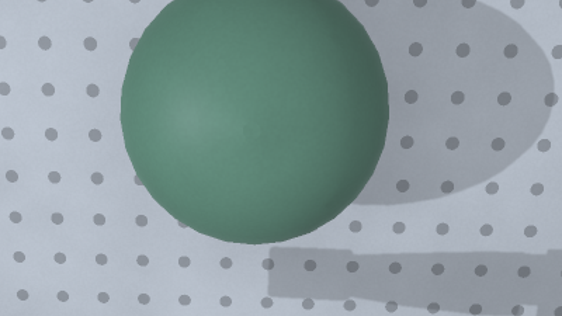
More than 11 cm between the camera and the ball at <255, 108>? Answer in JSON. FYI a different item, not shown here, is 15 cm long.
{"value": false}
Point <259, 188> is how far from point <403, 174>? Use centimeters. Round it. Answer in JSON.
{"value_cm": 8}
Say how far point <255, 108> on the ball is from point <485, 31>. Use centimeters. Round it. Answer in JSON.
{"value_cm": 9}
